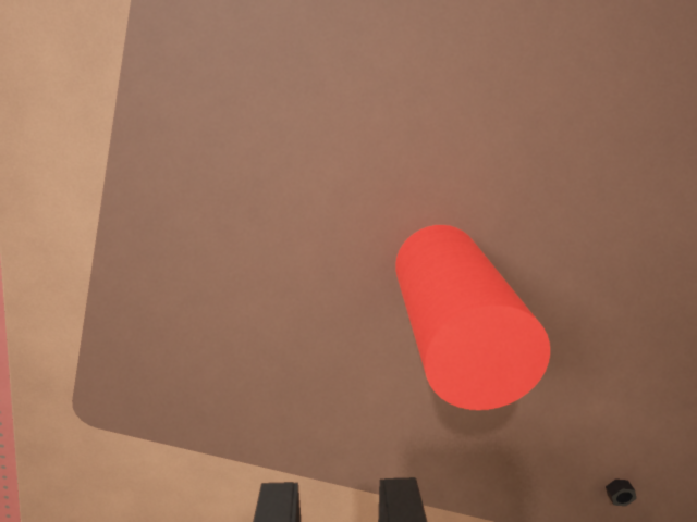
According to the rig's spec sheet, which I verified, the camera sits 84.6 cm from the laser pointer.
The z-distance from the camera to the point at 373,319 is 20.9 cm.
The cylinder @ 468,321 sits 12.7 cm from the camera.
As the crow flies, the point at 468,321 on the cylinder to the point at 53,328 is 18.9 cm.
